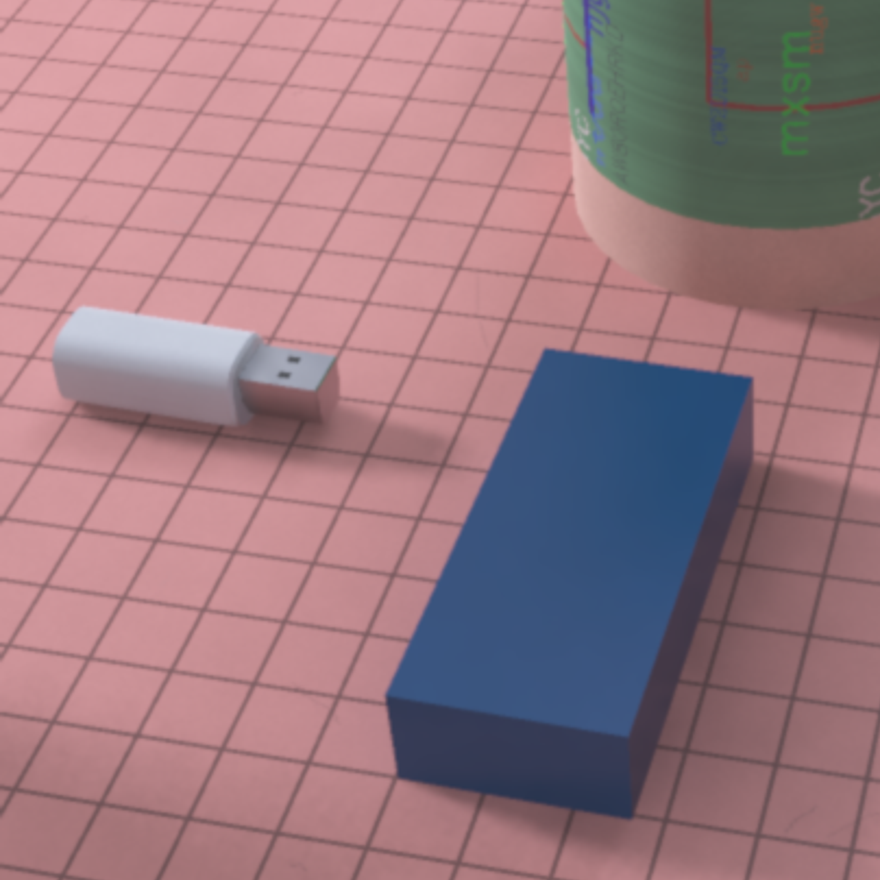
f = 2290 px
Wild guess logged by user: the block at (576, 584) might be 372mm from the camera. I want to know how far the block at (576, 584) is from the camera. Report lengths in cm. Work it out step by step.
Physical size ≈ 3.2 cm
Edges: (458, 539), (698, 619)
Size in pixels = √((698 - 458)² + (619 - 539)²) = 253 px
Distance from the camera = focal length × physical size / size in pixels = 2290 × 3.2 / 253 = 29.0 cm
